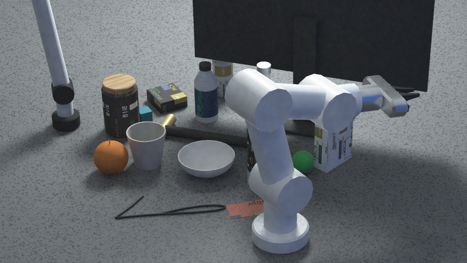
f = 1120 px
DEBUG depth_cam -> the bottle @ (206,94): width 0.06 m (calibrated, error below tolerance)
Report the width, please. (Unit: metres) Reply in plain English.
The answer is 0.06 m.
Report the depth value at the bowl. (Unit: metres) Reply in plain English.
2.79 m from the camera.
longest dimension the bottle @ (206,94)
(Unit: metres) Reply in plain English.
0.17 m.
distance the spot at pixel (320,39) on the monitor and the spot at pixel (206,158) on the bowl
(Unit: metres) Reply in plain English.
I get 0.42 m.
